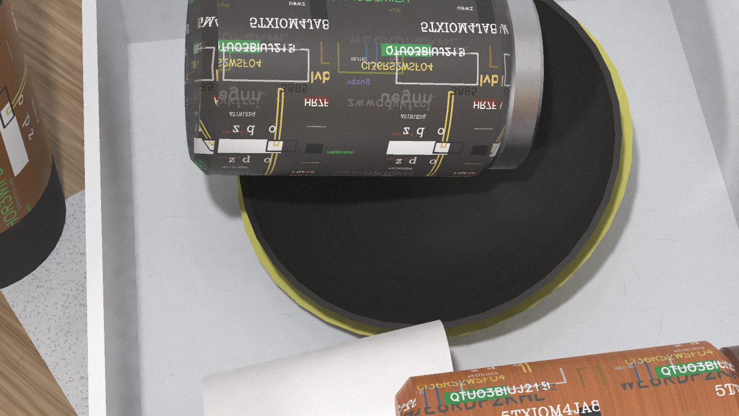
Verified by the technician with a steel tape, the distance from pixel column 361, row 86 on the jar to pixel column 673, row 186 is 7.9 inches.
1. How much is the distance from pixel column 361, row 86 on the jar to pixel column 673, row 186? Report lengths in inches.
7.9 inches.
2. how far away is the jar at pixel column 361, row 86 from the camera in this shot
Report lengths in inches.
26.2 inches.
